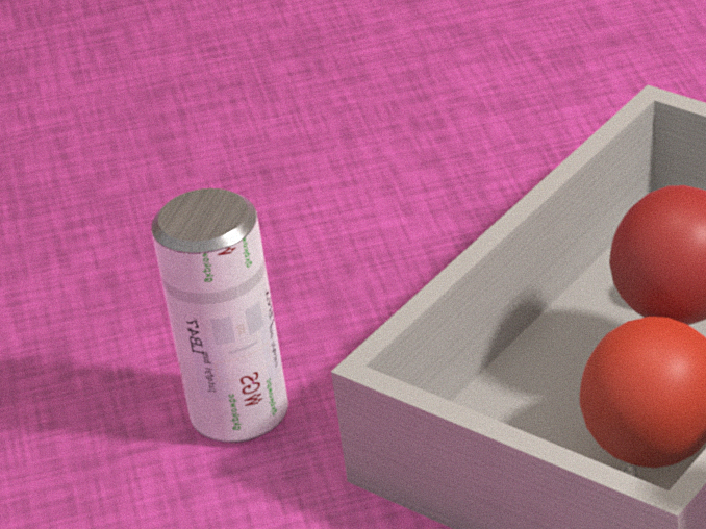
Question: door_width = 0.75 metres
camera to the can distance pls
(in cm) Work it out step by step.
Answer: Physical span: about 13.9 cm
Edge pixels: (198, 190), (240, 442)
Apparent span = sqrt((240 - 198)^2 + (442 - 190)^2) = 255 px
Focal length: about 2130 px
Depth = focal length * physical span / apparent span = 2130 * 13.9 / 255 = 116.1 cm
